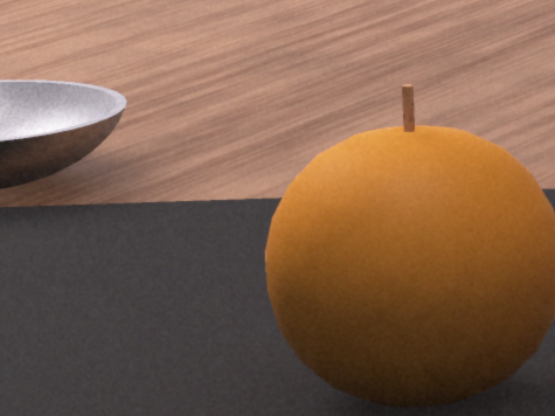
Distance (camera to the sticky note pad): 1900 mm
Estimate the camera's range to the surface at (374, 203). approximately 614 mm
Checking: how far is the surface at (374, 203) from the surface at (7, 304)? approximately 159 mm
